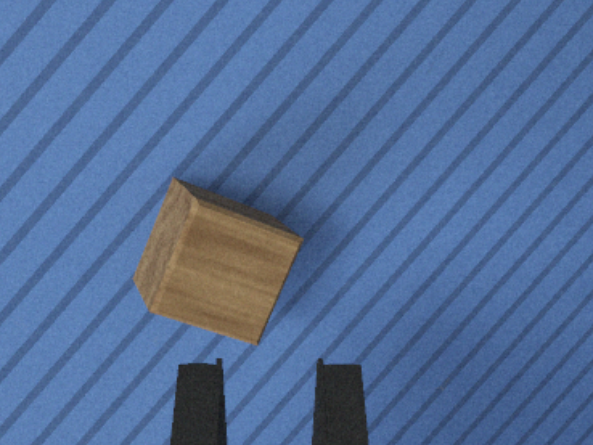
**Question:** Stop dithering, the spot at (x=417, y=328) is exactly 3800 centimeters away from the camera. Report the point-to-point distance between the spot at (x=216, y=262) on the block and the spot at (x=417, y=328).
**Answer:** About 6.9 centimeters

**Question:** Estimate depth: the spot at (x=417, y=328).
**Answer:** About 20.7 centimeters, going by the photo. Is 3800 centimeters a typo?

